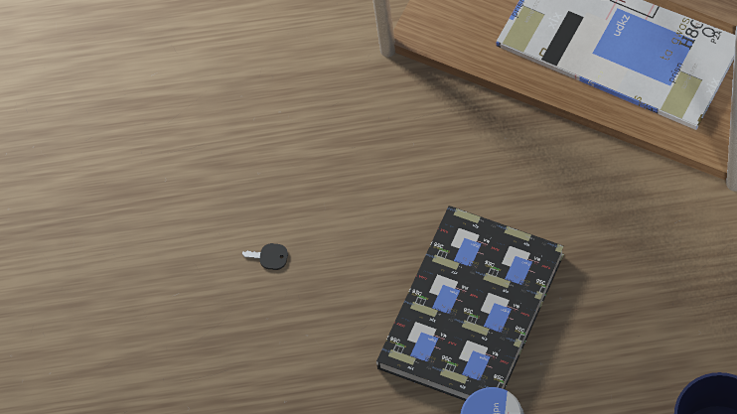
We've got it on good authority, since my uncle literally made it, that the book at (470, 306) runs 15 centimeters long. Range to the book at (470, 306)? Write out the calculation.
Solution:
Physical size = 15.0 cm, as given
Endpoints: (434, 389), (506, 225)
Size in the image = sqrt((506 - 434)**2 + (389 - 225)**2) = 179 px
Focal length ~ 3090 px
Depth = focal length * physical size / size in the image = 3090 * 15.0 / 179 = 258.9 cm
